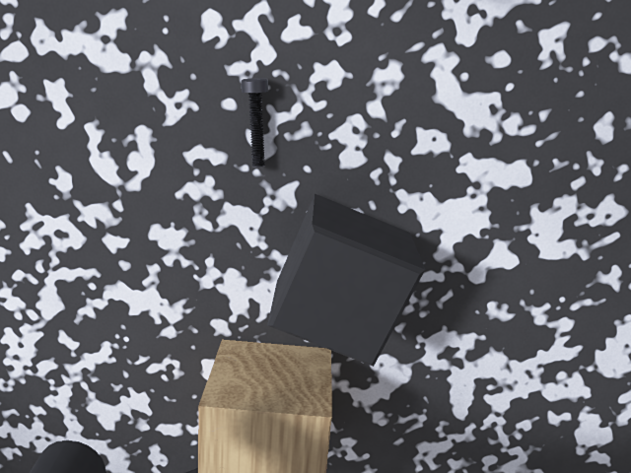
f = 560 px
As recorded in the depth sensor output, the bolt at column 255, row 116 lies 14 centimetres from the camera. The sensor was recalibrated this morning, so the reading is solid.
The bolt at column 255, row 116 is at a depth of 14 centimetres.
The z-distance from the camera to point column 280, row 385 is 15 centimetres.
